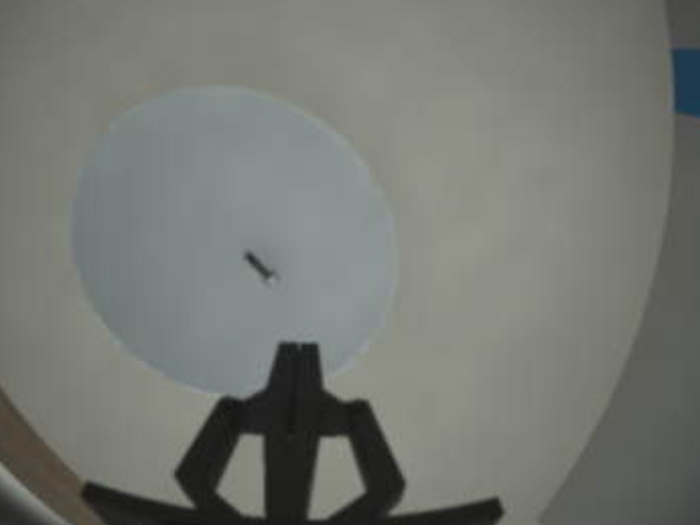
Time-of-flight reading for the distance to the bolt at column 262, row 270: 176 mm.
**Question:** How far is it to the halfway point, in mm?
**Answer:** That would be 88 mm.

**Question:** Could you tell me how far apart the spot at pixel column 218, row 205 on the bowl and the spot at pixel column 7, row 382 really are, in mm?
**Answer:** Straight line: 342 mm.

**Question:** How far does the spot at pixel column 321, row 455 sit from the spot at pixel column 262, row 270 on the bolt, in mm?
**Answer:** It comes to 188 mm.

